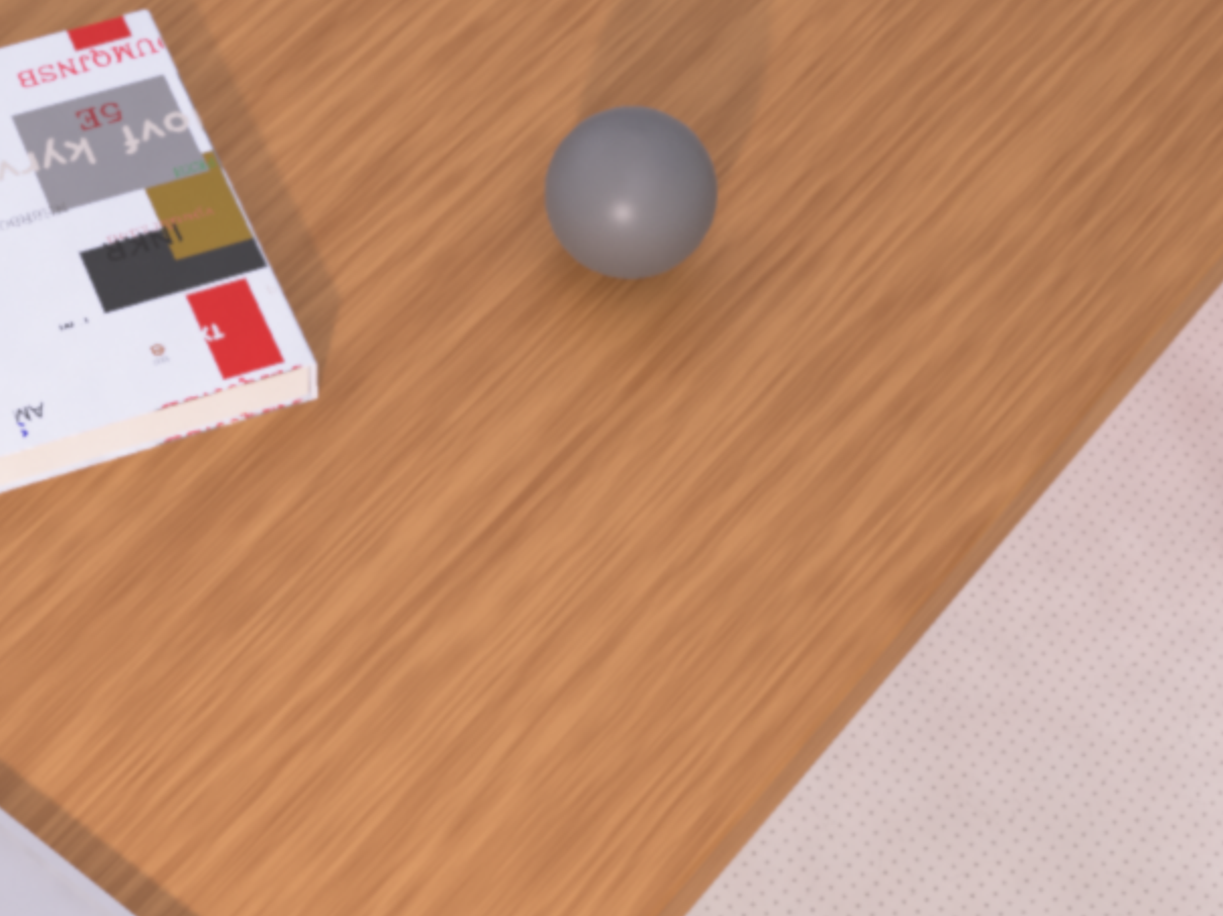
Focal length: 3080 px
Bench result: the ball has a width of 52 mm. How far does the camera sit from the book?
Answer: The camera is 957 mm from the book.
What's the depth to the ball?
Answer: 928 mm from the camera.
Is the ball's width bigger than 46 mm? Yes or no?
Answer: Yes
